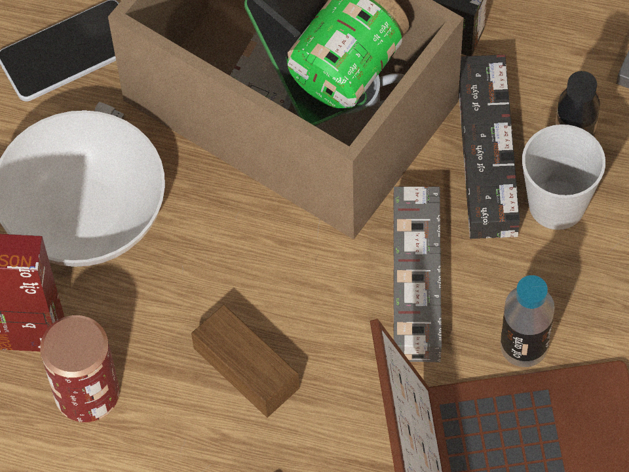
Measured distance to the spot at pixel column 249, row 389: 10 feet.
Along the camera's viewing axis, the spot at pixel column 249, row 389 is 10 feet out.
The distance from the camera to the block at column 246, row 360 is 10 feet.
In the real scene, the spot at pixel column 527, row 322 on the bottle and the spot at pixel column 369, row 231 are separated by 1 foot, point to point.
